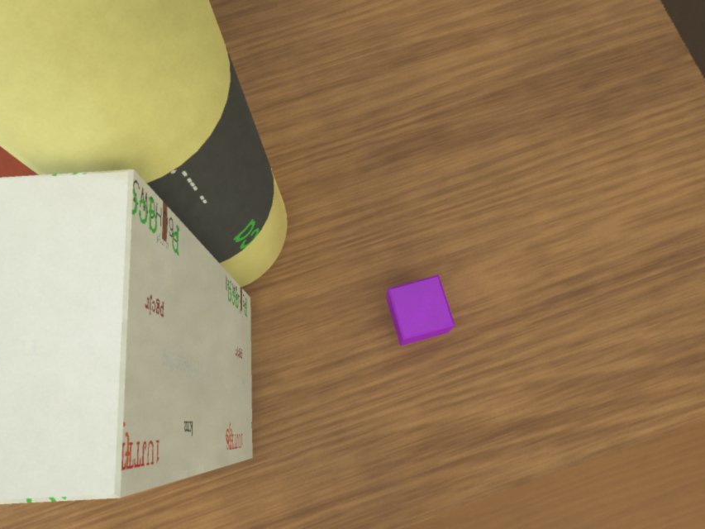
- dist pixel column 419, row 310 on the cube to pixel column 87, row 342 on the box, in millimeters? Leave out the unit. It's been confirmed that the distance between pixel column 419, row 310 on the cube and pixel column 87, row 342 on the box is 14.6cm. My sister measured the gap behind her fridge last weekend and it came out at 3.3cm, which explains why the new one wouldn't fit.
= 146
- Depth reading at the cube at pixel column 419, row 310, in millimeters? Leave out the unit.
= 243
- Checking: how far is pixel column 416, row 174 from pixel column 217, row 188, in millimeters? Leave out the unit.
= 127
